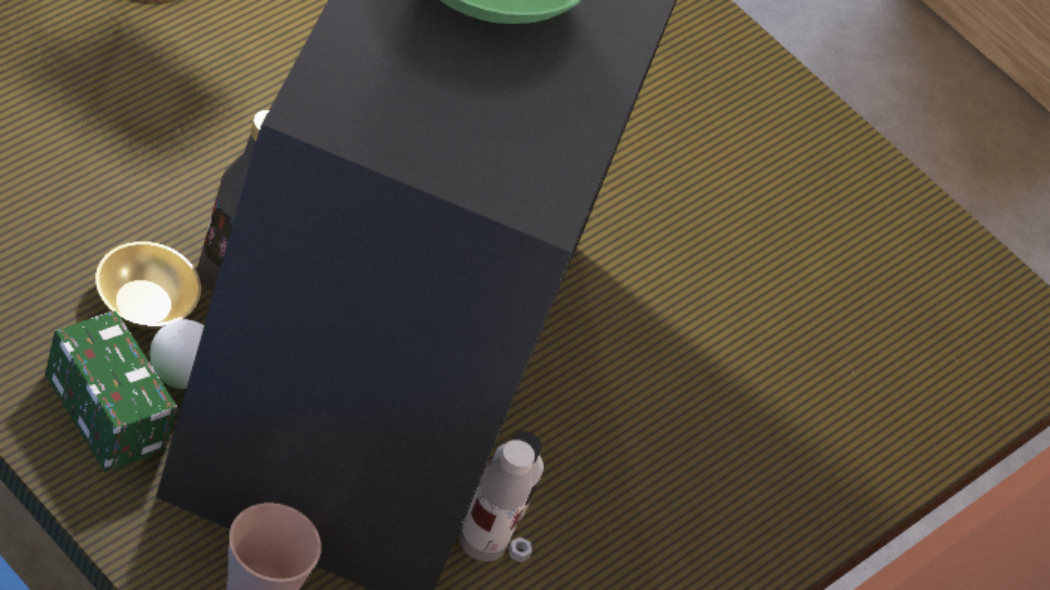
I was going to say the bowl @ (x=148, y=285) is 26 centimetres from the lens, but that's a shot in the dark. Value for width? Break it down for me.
Distance from the camera ≈ 320.3 cm
Edge pixels: (102, 302), (191, 266)
Size in the image = √((191 - 102)² + (302 - 266)²) = 96 px
Focal length ≈ 3240 px
Physical size = distance from the camera × size in the image / focal length = 320.3 × 96 / 3240 = 9.5 cm
